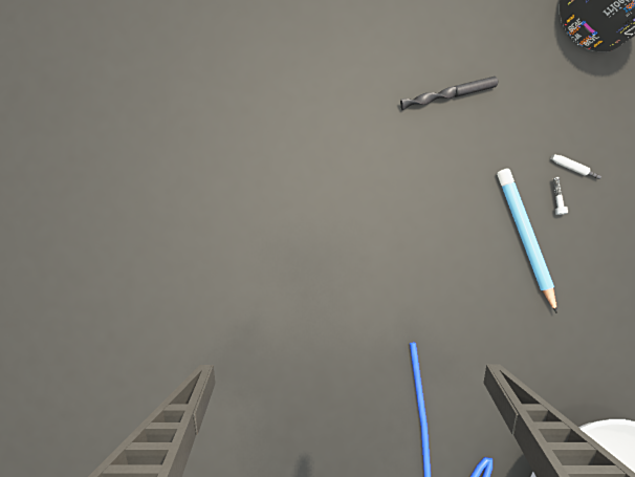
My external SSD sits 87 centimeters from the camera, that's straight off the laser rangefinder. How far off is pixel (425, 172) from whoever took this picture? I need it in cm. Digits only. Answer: 34.8
